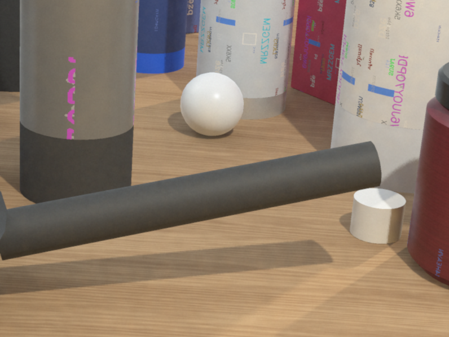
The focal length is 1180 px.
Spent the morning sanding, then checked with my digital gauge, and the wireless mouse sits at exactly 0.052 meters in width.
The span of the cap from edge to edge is 0.027 meters.
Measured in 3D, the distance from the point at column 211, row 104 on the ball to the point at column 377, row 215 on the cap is 0.16 meters.
